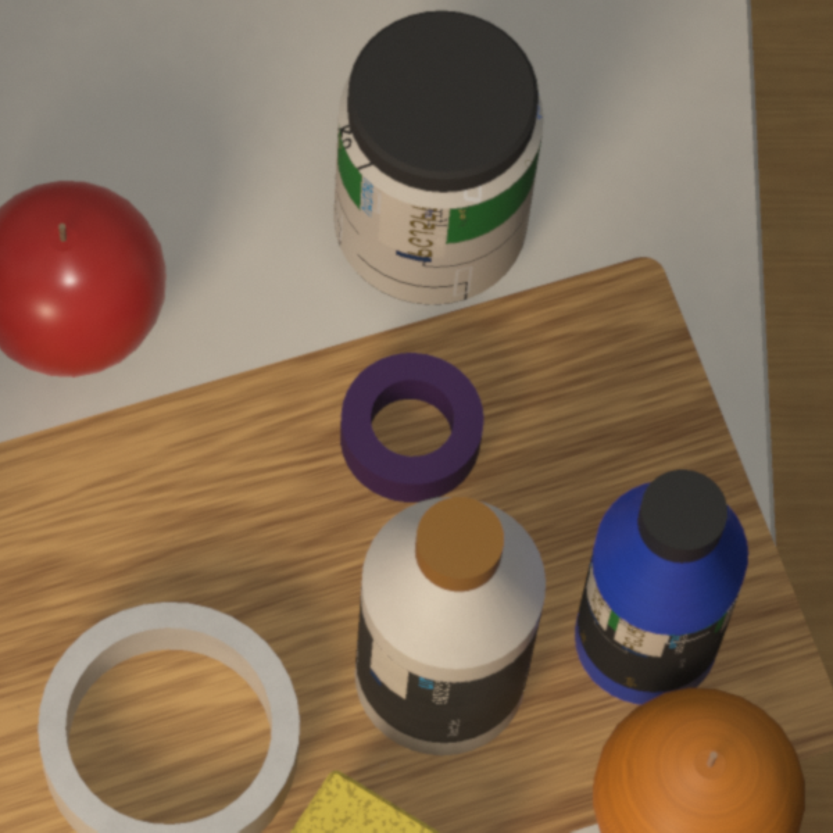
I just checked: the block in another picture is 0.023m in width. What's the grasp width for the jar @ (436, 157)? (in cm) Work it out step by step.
Depth ≈ 133.5 cm
Endpoints: (338, 148), (535, 166)
Span in pixels = √((535 - 338)² + (166 - 148)²) = 198 px
Focal length ≈ 3580 px
Actual span = depth · span in pixels / focal length = 133.5 · 198 / 3580 = 7.4 cm
